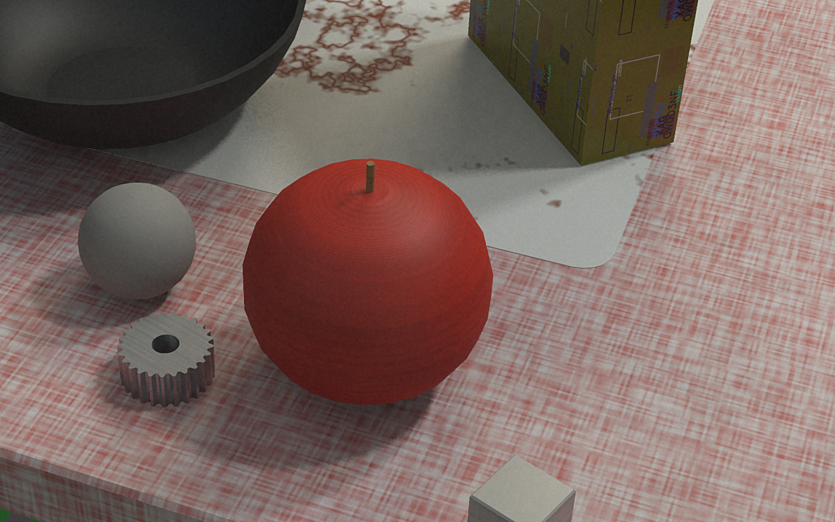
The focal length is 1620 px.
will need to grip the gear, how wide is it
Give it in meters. Roughly 0.03 m.
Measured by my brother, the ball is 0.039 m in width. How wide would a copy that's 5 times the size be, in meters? 0.195 m.
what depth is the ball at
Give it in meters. Roughly 0.535 m.
